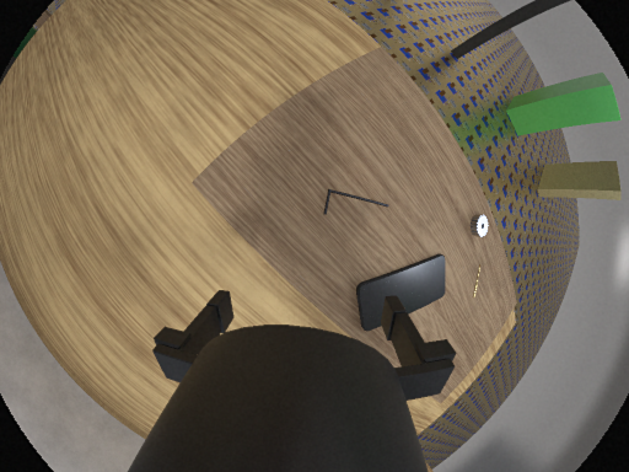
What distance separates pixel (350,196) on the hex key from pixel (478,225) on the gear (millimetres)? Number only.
227
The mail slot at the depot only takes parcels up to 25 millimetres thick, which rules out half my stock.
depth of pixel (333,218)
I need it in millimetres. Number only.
240
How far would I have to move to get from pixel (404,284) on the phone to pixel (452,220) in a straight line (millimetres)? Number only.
126
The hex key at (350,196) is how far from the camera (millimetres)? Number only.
238
